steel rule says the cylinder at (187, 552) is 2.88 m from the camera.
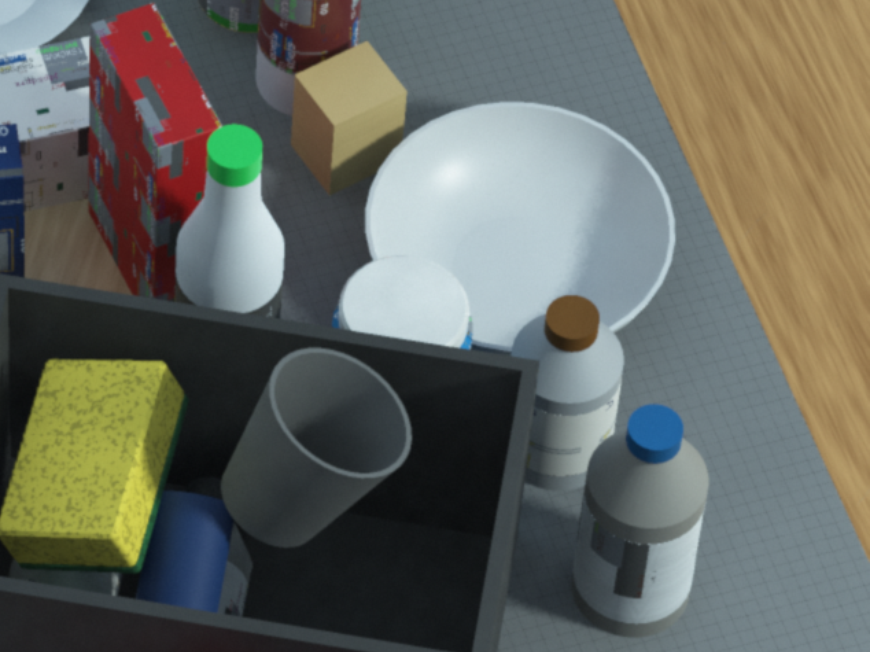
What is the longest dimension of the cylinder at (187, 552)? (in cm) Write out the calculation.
Depth ≈ 288.0 cm (from the question)
Opposite edges: (176, 606), (196, 494)
Size in pixels = √((196 − 176)² + (606 − 494)²) = 114 px
Focal length ≈ 5420 px
Actual size = depth × size in pixels / focal length = 288.0 × 114 / 5420 = 6.1 cm
